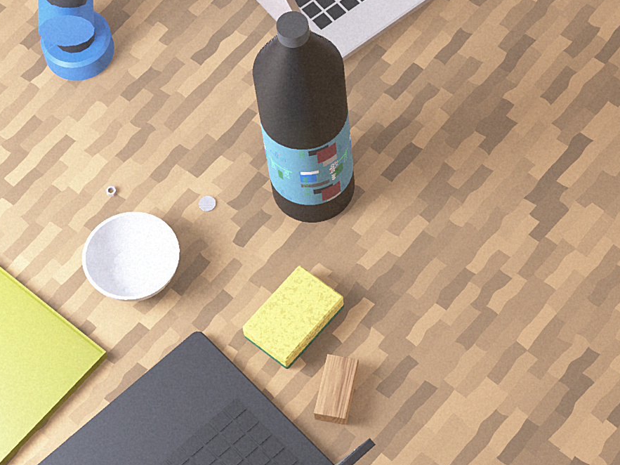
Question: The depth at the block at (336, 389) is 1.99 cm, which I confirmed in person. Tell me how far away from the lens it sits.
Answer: Roughly 1.99 metres. The 1.99 cm figure must have the wrong number or unit.

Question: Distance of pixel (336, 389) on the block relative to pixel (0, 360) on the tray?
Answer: About 0.35 metres.

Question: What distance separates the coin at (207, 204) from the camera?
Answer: It's roughly 2.12 metres from the lens.

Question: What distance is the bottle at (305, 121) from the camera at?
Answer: Somewhere near 1.91 metres.

